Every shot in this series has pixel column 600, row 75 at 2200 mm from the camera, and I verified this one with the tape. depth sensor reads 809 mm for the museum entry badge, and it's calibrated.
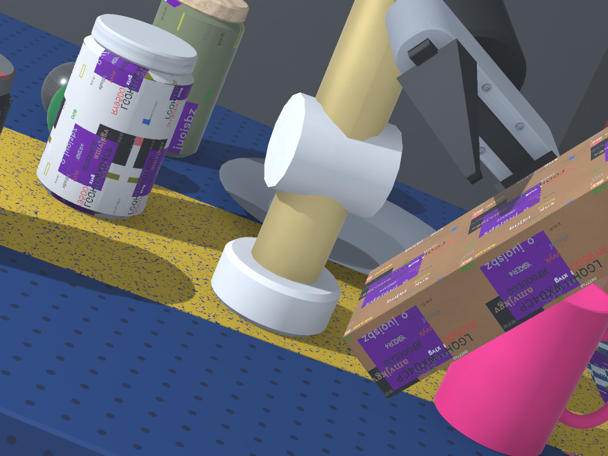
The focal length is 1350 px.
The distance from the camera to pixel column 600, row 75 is 2200 mm.
